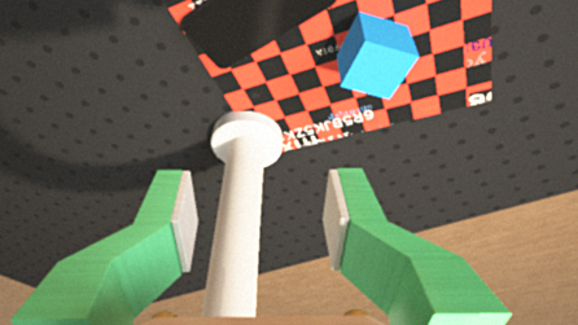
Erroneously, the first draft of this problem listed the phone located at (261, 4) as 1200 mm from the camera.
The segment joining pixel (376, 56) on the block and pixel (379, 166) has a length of 226 mm.
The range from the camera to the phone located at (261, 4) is 346 mm.
